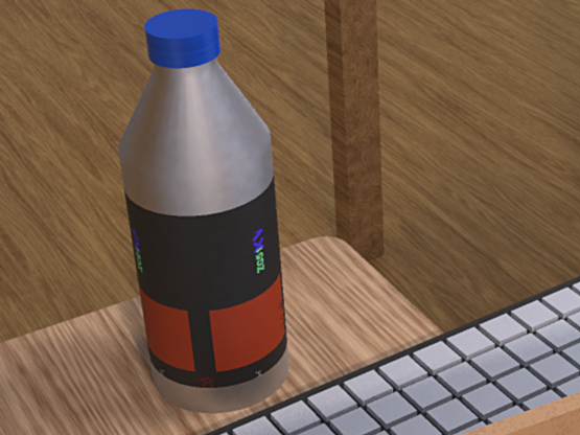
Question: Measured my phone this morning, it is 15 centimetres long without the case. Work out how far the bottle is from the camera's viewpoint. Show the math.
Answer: Actual size ≈ 18.4 cm
Edge pixels: (182, 10), (218, 412)
Size in the image = √((218 − 182)² + (412 − 10)²) = 404 px
Focal length ≈ 1350 px
Depth = focal length × actual size / size in the image = 1350 × 18.4 / 404 = 61.5 cm
